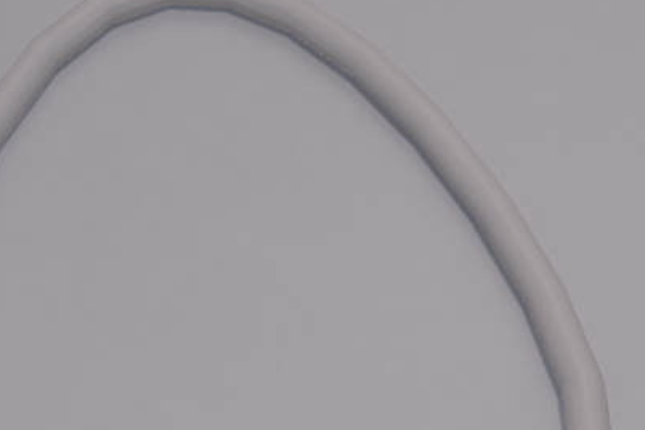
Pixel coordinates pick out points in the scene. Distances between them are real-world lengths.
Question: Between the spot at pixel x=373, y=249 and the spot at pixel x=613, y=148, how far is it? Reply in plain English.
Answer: ~3.6cm

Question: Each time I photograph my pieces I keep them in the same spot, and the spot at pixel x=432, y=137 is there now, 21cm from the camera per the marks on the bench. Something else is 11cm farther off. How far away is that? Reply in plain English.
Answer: It works out to 32cm.

